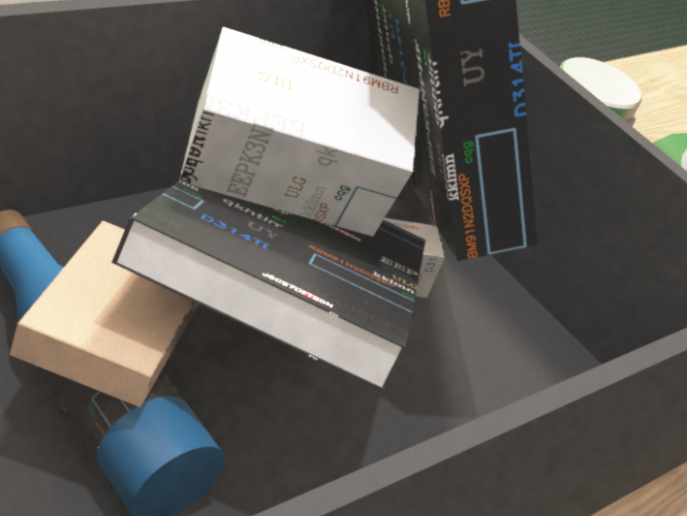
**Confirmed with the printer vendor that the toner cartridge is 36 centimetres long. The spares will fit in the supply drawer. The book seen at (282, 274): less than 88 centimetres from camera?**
yes

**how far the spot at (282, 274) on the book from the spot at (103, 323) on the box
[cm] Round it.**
10 centimetres

